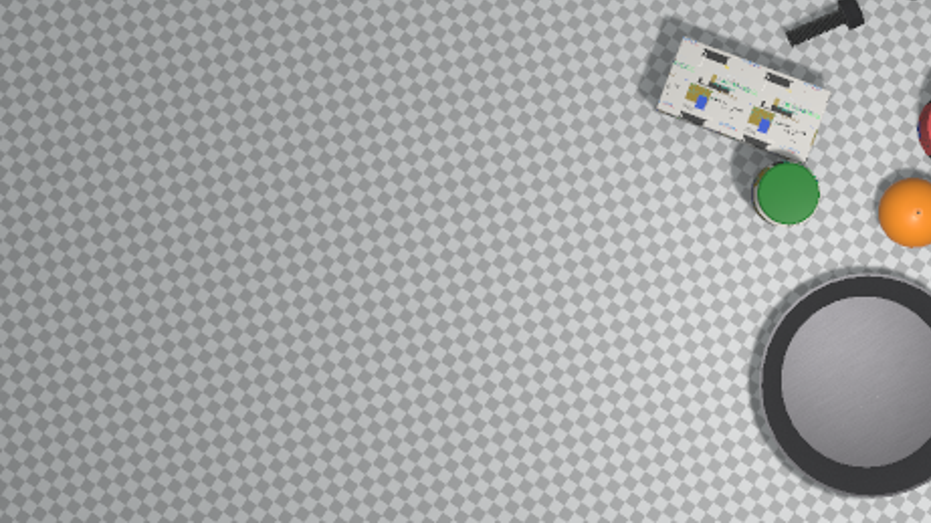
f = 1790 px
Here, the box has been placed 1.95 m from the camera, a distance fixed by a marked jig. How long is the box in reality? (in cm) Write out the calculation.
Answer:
Depth = 195.0 cm (your figure)
Endpoints: (669, 73), (816, 128)
Size in the image = √((816 − 669)² + (128 − 73)²) = 157 px
Actual size = depth × size in the image ÷ focal length = 195.0 × 157 ÷ 1790 = 17.1 cm
